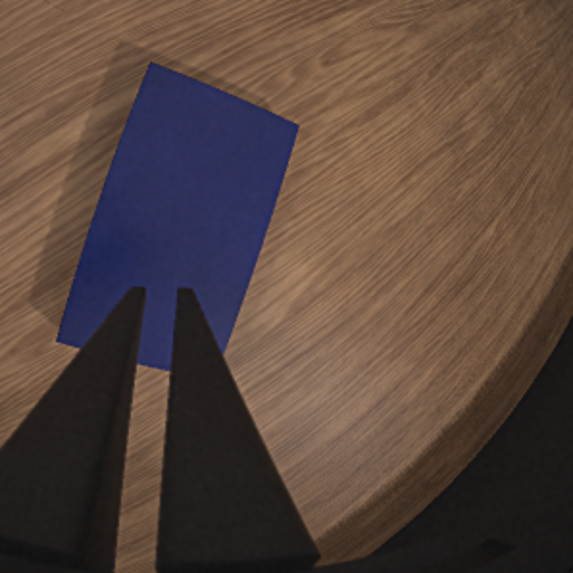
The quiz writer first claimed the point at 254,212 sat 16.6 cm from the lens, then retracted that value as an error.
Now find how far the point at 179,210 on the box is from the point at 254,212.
4.4 cm

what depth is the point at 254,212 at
21.9 cm

